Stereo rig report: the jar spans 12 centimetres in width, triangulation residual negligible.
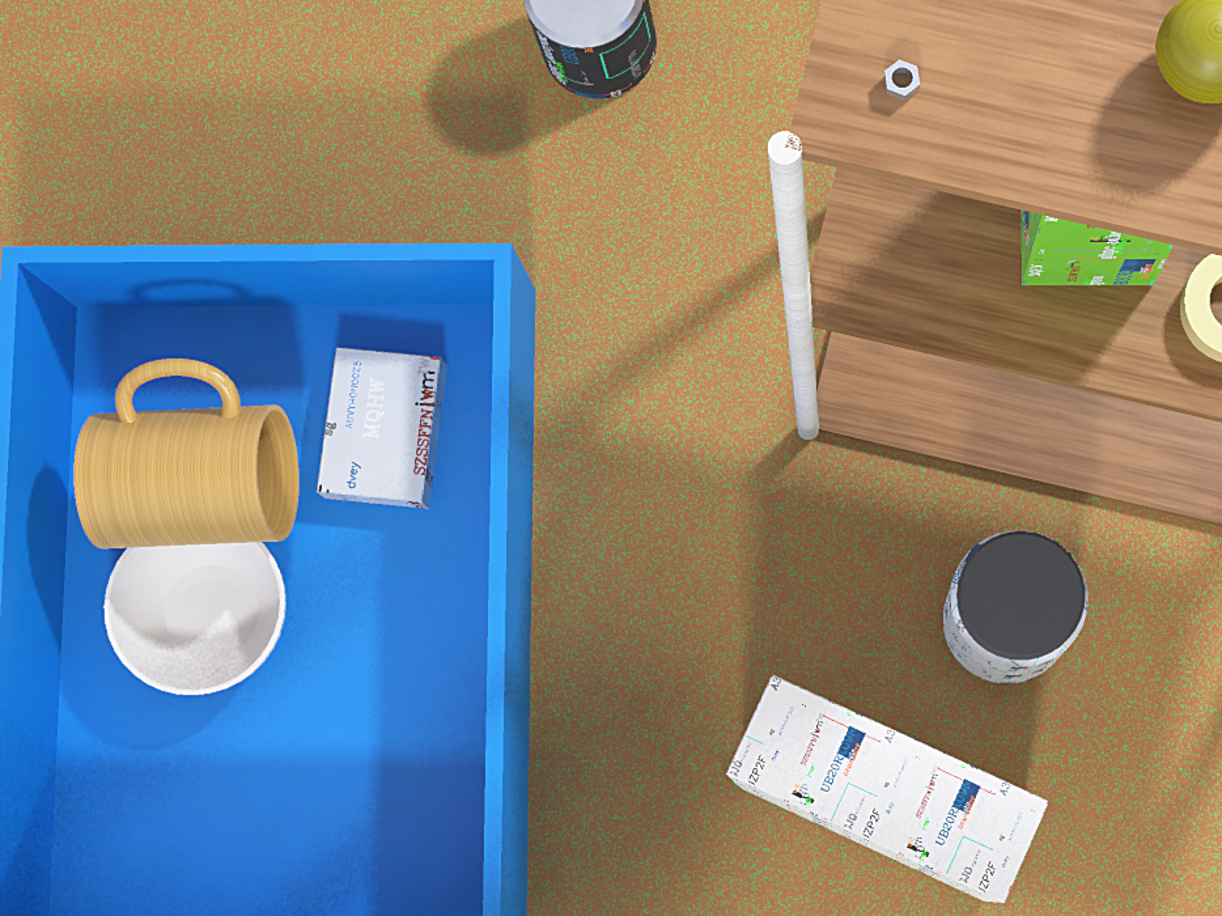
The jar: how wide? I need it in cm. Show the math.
Actual span = 12.0 cm (from the question)
So the width is 12.0 cm.
